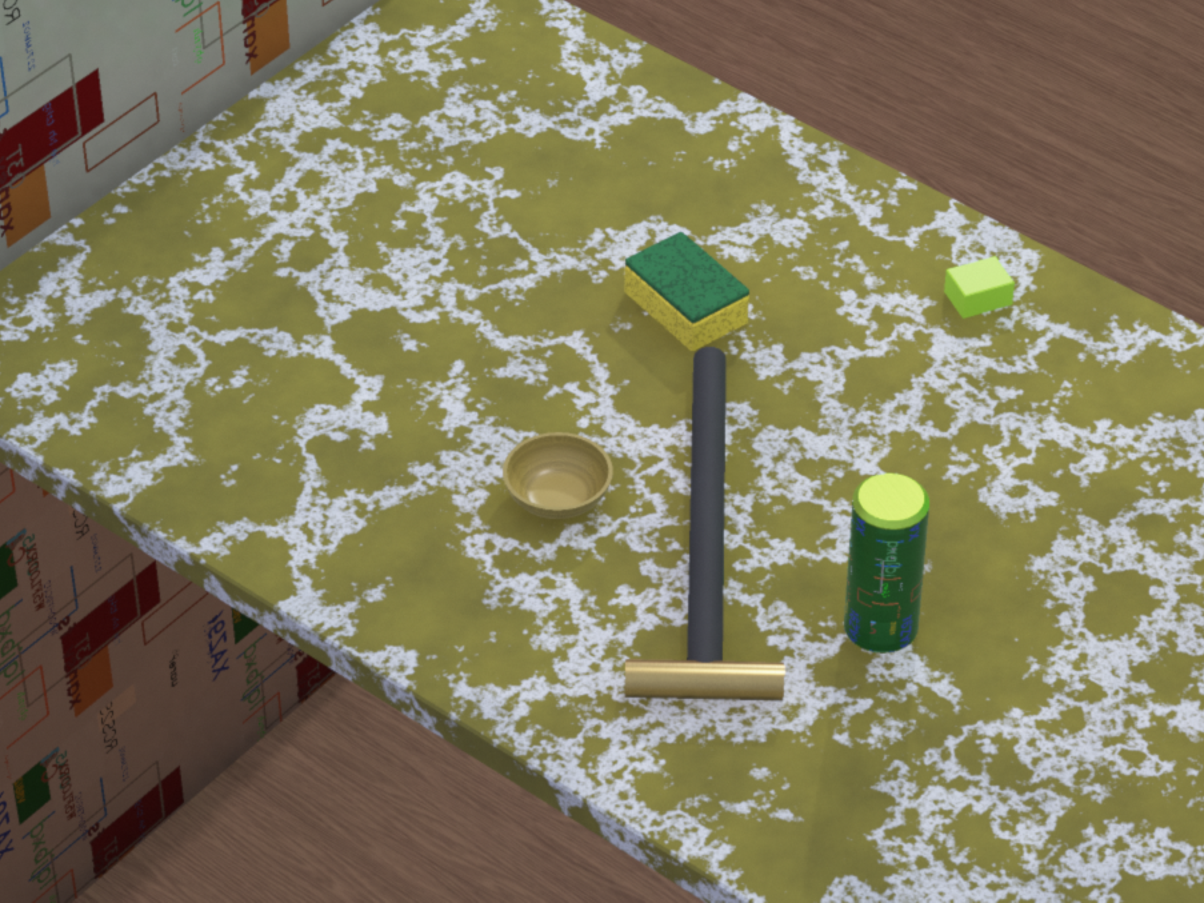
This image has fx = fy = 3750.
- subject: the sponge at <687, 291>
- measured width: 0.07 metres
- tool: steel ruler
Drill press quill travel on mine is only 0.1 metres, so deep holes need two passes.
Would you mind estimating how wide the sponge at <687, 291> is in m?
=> 0.07 metres
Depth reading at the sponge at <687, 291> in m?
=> 3.05 metres
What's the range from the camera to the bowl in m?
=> 2.94 metres
